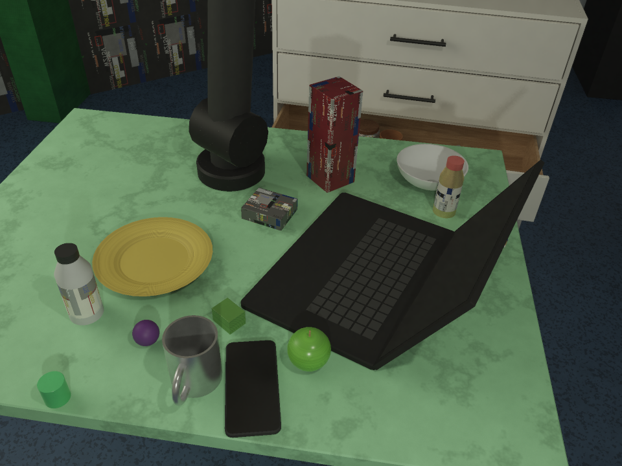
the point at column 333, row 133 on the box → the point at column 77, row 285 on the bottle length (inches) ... 19.9
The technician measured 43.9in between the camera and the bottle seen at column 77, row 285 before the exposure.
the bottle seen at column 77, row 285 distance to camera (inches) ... 43.9
